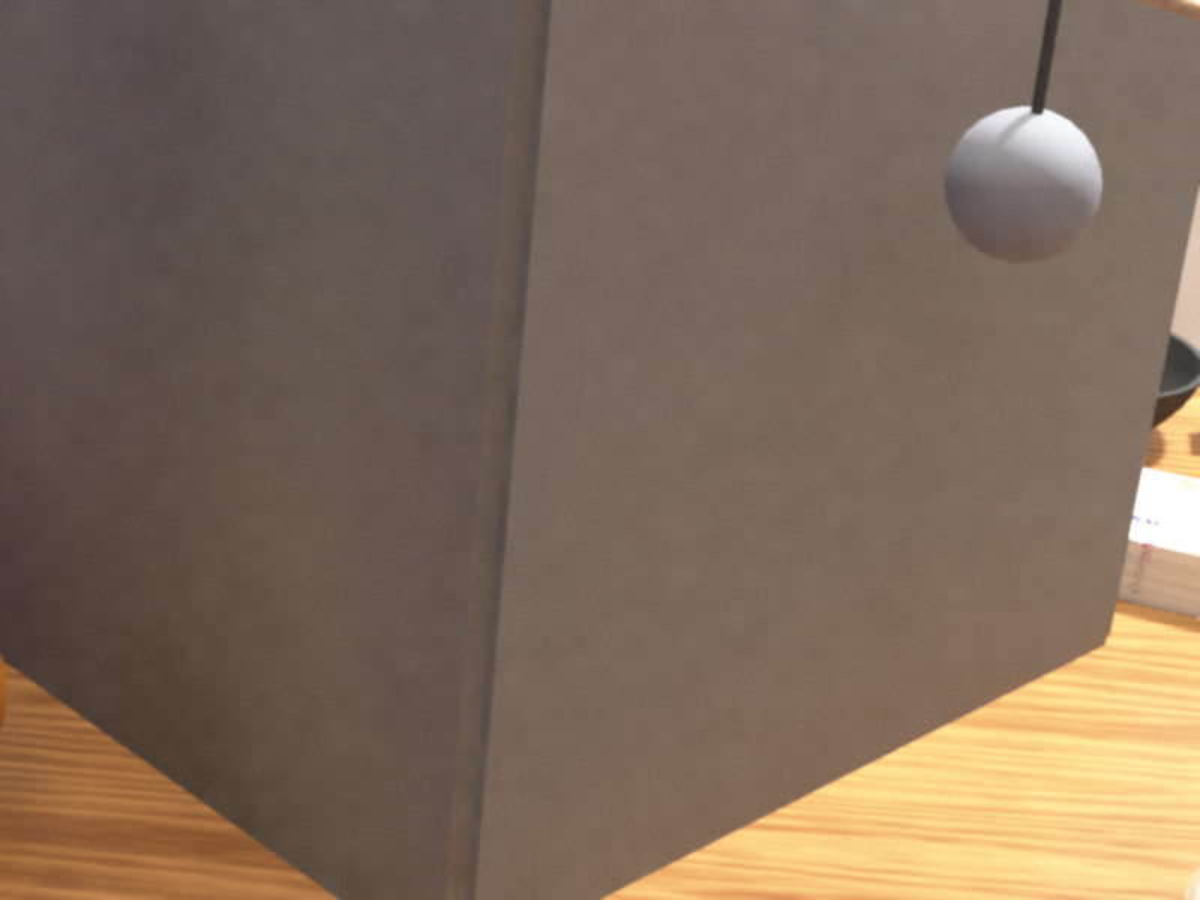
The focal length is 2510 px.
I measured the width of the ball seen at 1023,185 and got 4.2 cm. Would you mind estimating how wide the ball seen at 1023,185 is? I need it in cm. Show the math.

True span = 4.2 cm, as given
No estimate is needed, so the answer is 4.2 cm.
